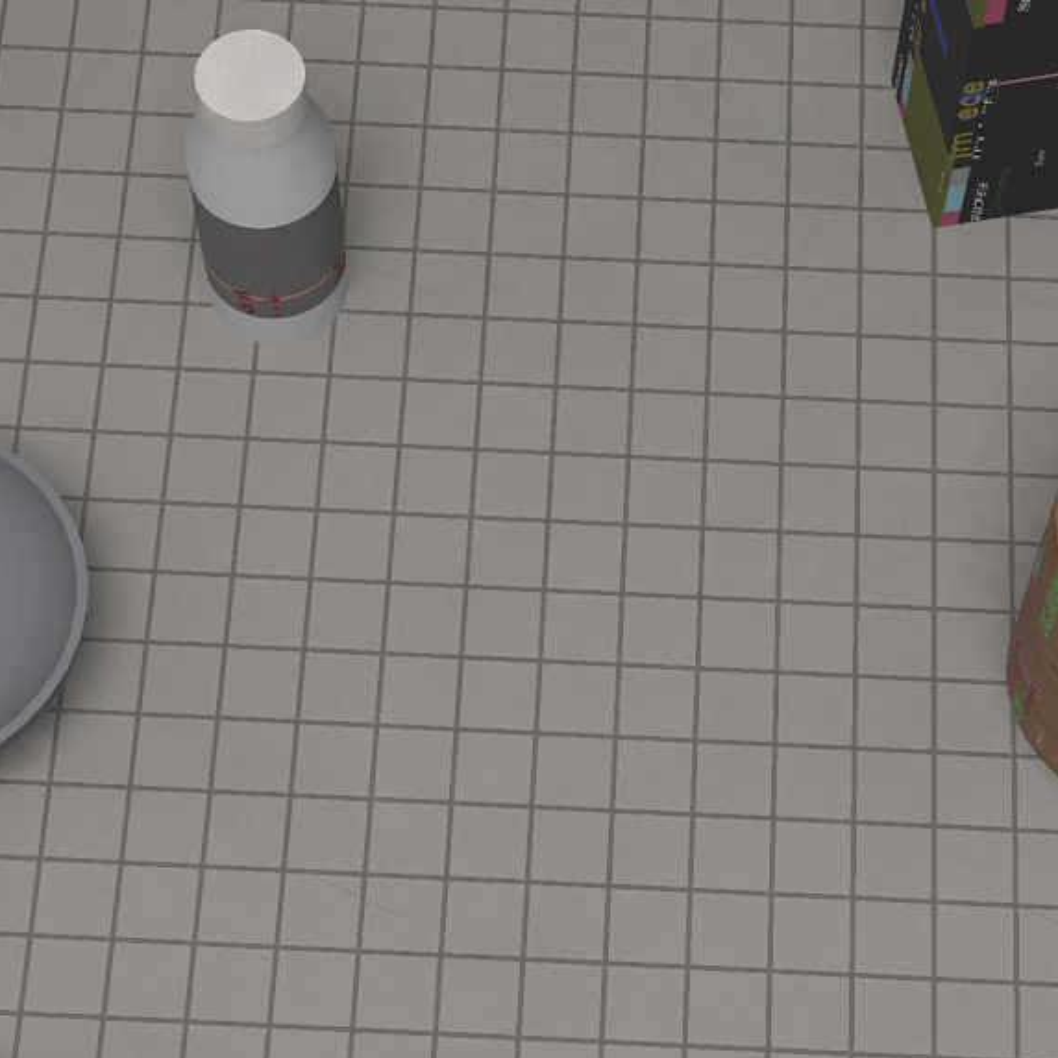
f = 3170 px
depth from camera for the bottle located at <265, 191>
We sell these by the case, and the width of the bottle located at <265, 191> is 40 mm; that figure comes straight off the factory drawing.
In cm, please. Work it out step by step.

Actual span = 4.0 cm, as given
Edges: (193, 194), (337, 178)
Span in pixels = sqrt((337 - 193)^2 + (194 - 178)^2) = 145 px
Depth = focal length * actual span / span in pixels = 3170 * 4.0 / 145 = 87.4 cm
